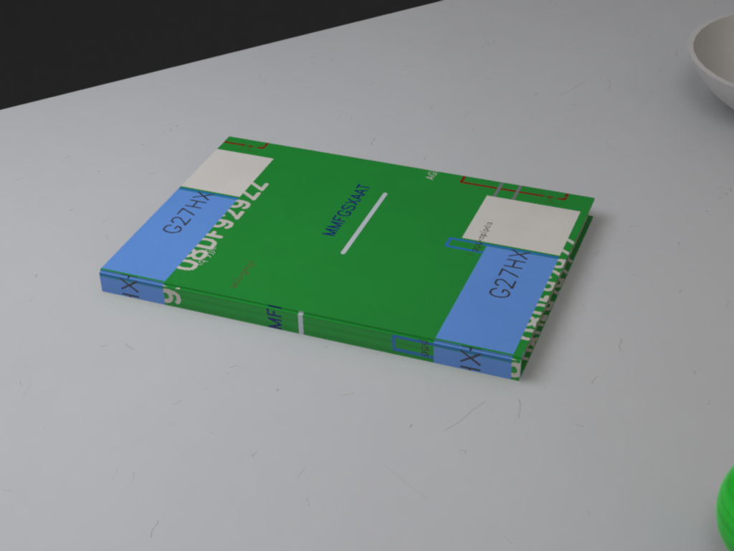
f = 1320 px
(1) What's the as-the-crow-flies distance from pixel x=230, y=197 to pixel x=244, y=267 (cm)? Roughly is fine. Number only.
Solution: 6
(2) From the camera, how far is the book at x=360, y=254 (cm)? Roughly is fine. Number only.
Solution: 54
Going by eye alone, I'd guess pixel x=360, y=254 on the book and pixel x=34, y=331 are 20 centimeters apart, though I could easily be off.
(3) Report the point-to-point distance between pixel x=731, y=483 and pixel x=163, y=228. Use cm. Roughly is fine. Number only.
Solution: 27
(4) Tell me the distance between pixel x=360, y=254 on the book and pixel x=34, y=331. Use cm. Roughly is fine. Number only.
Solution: 13
